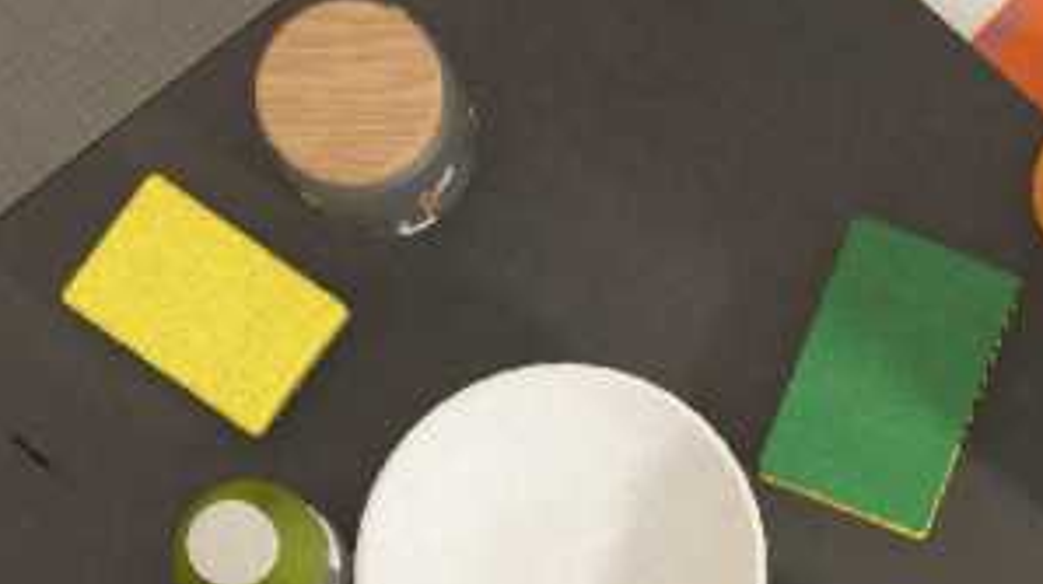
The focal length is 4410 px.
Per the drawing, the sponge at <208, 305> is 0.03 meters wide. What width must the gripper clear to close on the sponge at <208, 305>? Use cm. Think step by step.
True span = 3.0 cm (given)
So the width is 3.0 cm.
